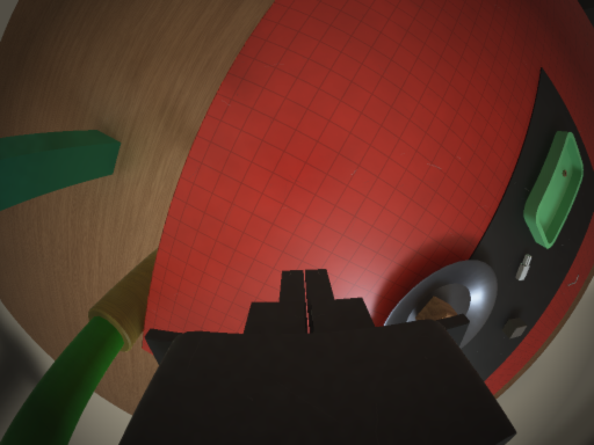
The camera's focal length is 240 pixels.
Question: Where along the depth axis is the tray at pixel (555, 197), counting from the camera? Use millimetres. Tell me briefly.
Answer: The depth is 204 millimeters.

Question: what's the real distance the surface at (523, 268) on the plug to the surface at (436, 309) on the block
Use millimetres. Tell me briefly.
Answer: I'd say 180 millimeters.

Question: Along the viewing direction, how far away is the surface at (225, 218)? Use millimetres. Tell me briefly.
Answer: Its depth is about 219 millimeters.

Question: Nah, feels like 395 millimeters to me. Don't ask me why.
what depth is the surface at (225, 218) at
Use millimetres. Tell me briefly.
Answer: It's roughly 219 millimeters from the lens.

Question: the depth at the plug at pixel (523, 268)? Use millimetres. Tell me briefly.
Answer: About 231 millimeters.

